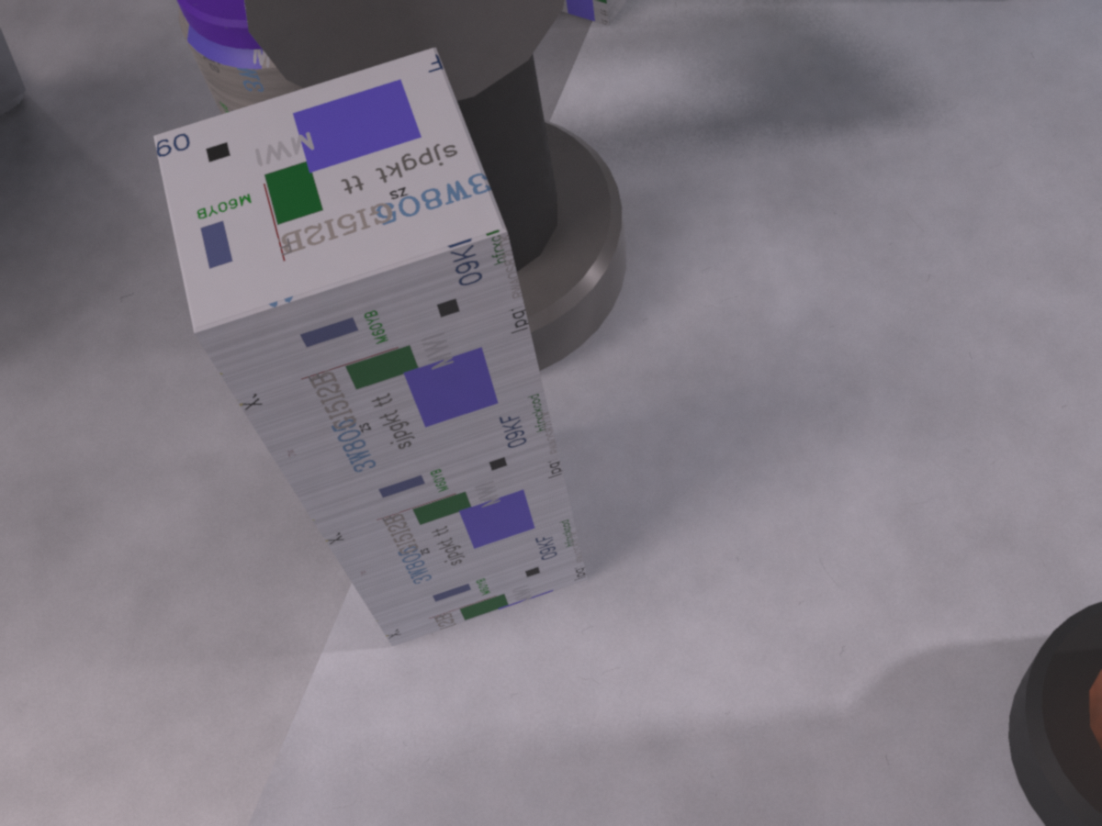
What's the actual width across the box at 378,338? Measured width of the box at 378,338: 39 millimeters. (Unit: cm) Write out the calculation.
Real size = 3.9 cm, as given
There's nothing to calculate: the width is 3.9 cm.
